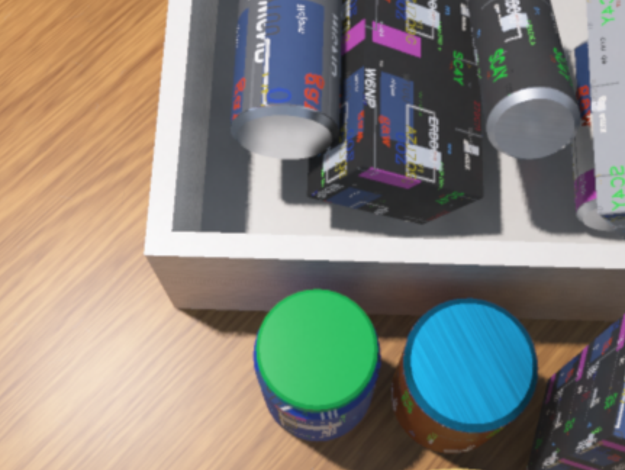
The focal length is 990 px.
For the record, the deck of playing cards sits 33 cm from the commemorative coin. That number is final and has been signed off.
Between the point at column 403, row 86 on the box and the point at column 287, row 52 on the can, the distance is 8.1 cm.
